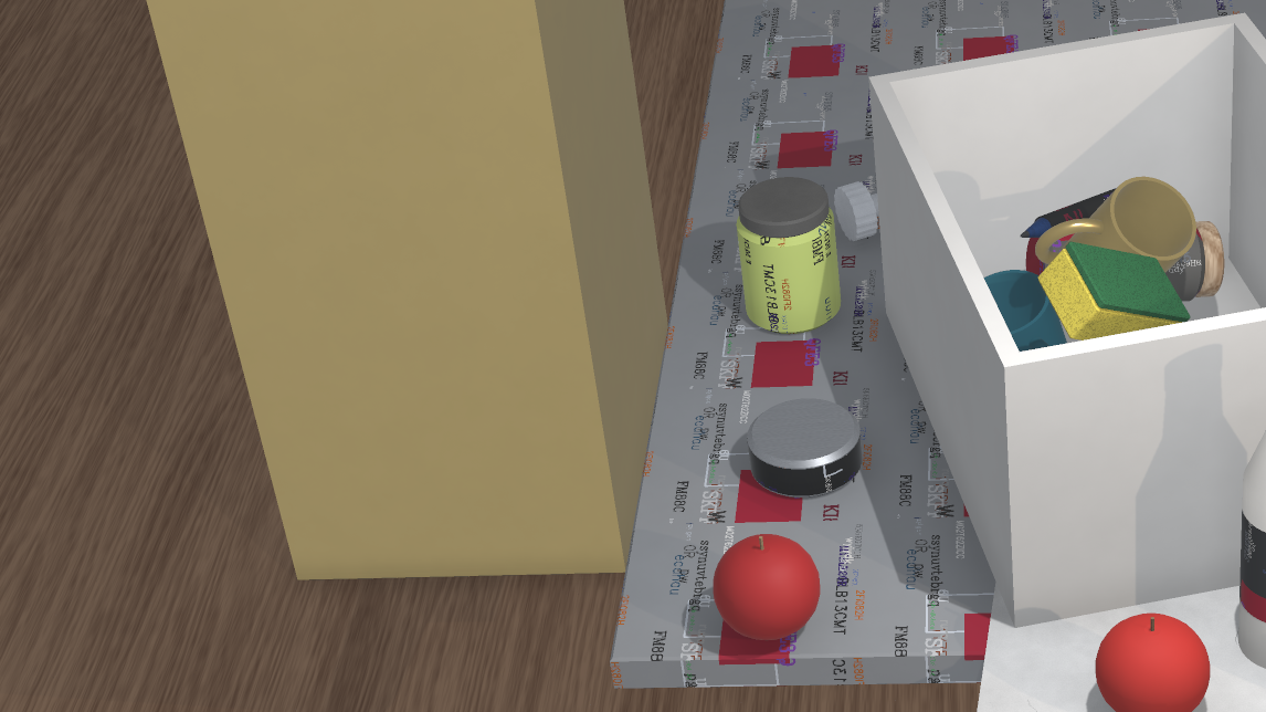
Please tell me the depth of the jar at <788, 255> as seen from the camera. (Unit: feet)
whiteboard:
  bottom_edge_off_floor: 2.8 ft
6.3 ft
